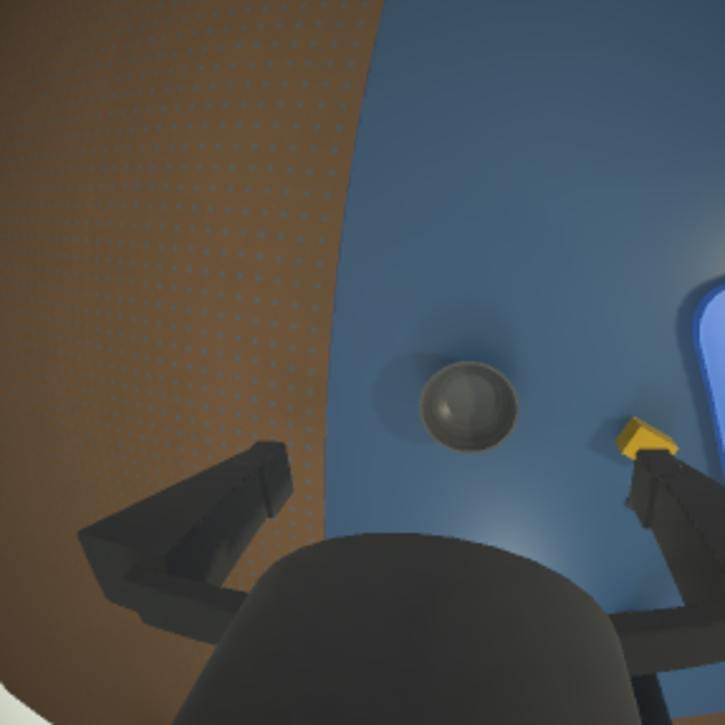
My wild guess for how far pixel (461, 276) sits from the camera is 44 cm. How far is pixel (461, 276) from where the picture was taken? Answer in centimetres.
41.9
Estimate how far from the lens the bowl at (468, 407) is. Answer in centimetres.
44.8
